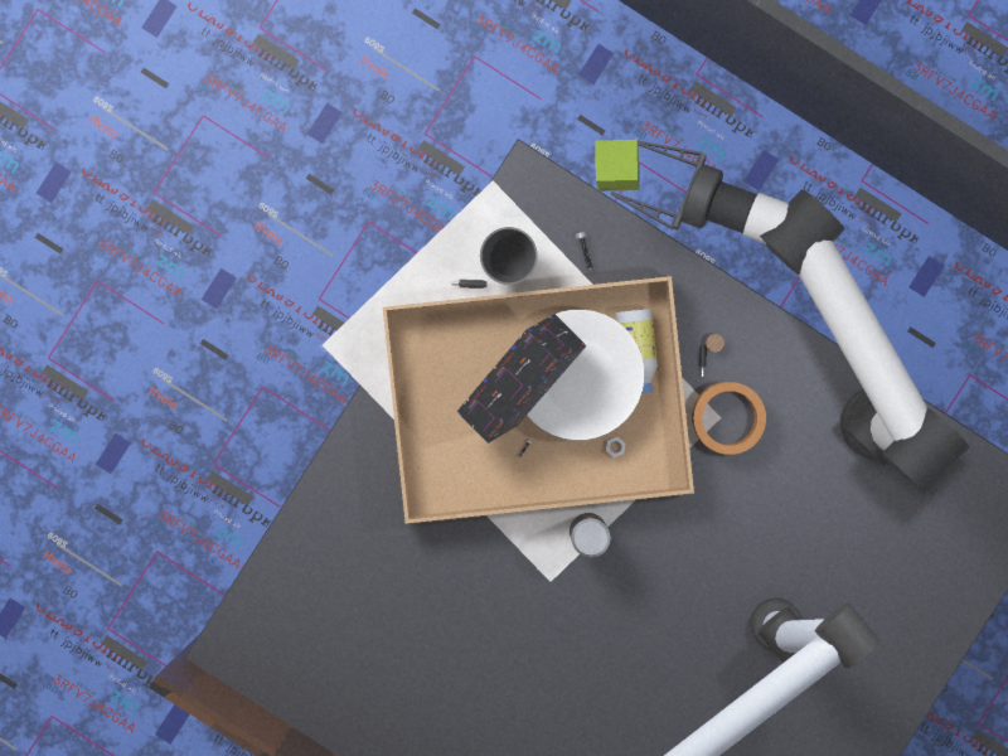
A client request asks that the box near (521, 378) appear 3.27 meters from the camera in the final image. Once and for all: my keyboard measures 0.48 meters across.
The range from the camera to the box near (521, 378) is 3.83 meters.
